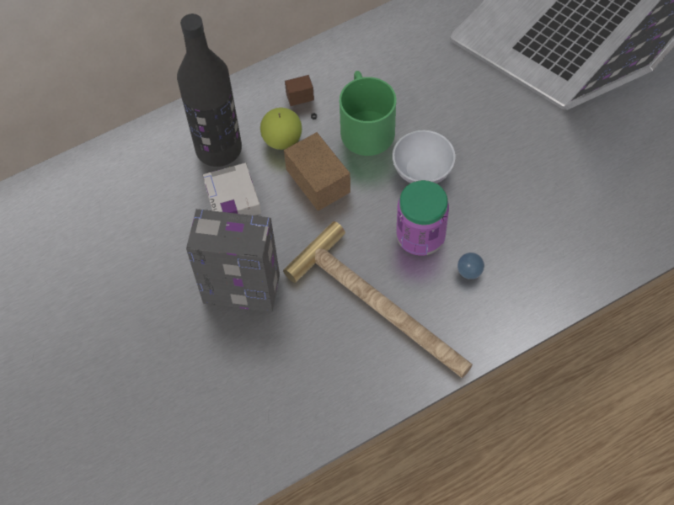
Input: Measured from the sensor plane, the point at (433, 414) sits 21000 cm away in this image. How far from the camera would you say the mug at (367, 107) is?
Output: 174 cm.
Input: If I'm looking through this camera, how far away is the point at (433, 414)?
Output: I think there's been a mix-up: it looks like 247 cm, not 21000 cm.
